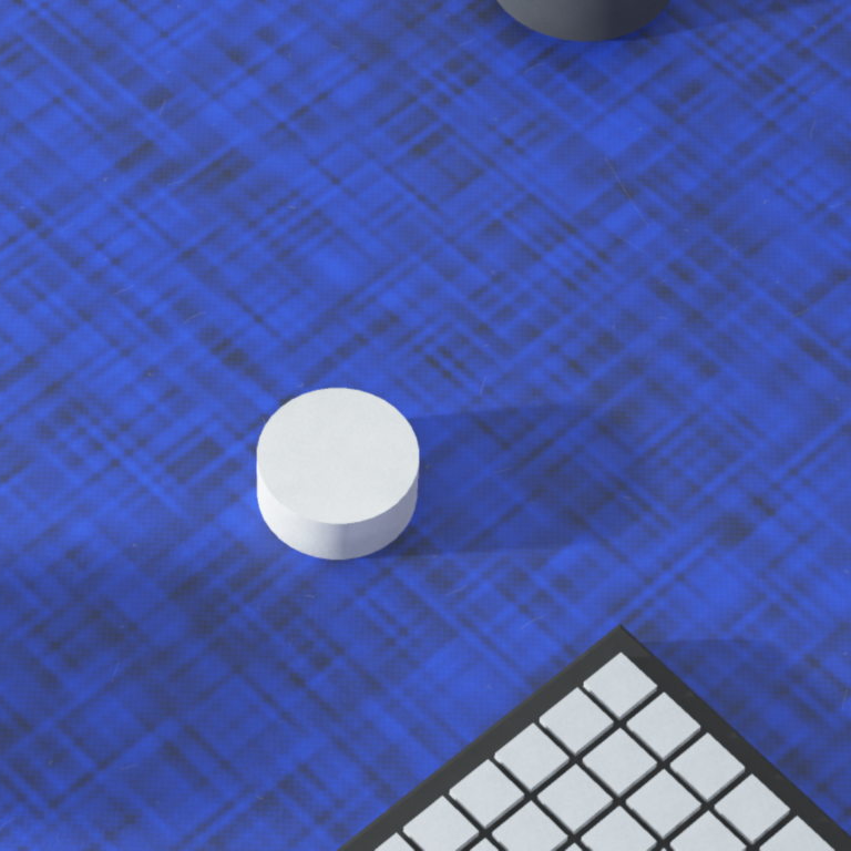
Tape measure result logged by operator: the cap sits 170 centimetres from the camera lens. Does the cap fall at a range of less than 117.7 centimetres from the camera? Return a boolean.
False

